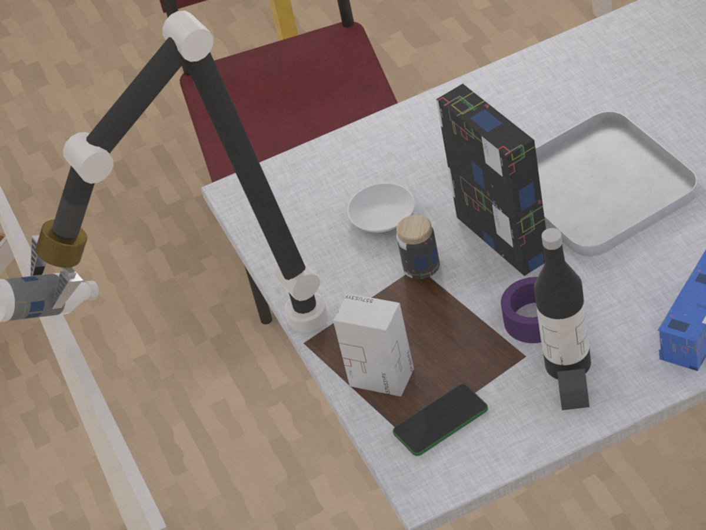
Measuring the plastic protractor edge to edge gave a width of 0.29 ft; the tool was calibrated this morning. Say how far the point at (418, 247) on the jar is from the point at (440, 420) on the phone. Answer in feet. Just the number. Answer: 1.1
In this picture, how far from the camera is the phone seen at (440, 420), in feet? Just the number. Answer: 10.3
